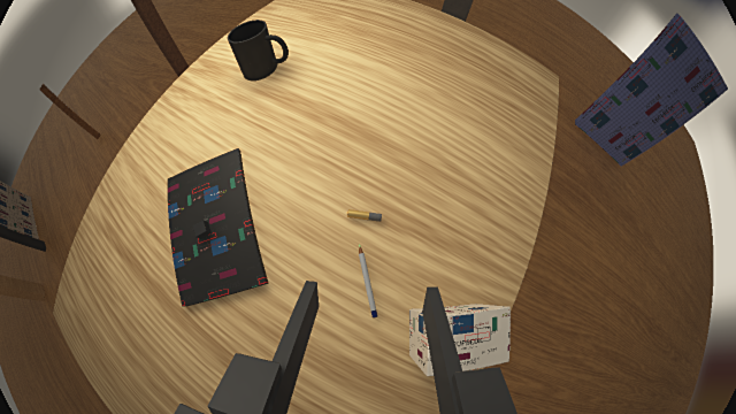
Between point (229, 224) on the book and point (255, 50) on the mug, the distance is 29 cm.
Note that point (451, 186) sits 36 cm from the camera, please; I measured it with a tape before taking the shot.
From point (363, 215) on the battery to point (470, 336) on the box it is 19 cm.
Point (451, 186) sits 36 cm from the camera.
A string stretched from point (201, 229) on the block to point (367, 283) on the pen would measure 24 cm.
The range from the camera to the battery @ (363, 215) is 33 cm.
